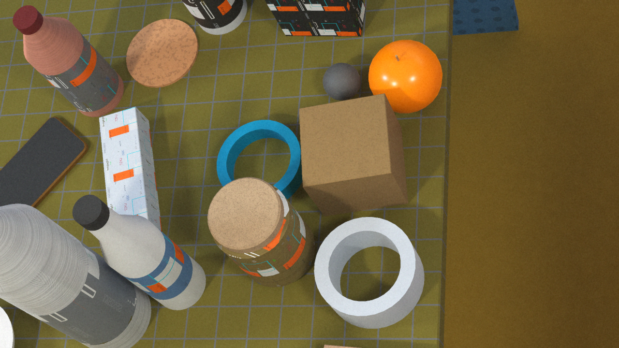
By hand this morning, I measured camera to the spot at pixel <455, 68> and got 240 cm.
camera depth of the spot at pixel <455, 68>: 240 cm
